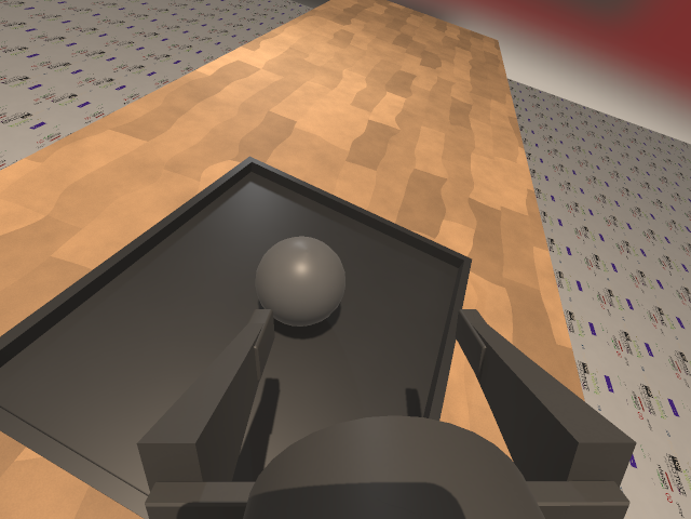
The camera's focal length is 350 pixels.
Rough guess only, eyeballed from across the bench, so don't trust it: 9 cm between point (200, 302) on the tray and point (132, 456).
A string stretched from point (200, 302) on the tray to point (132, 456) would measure 11 cm.
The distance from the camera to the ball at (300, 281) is 23 cm.
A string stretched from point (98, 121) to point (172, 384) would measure 33 cm.
